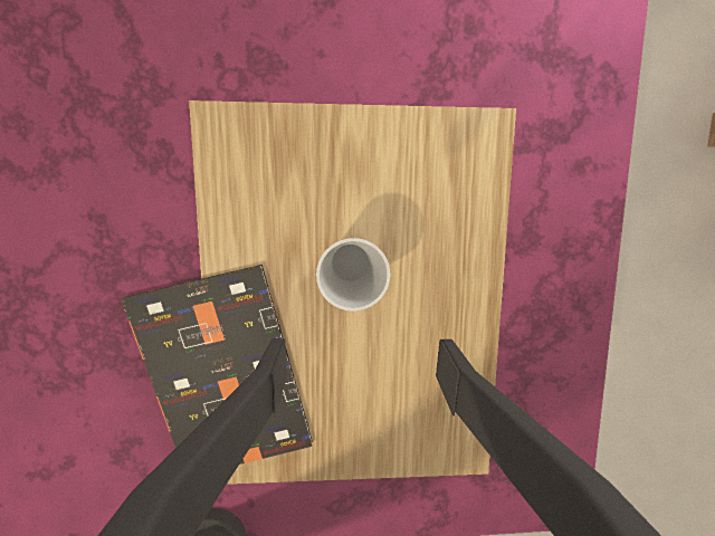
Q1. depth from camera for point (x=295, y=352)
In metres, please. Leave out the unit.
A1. 0.436

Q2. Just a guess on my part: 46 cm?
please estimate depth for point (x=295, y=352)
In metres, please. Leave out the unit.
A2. 0.436

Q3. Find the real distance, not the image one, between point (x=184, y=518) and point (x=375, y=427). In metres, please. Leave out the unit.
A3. 0.4

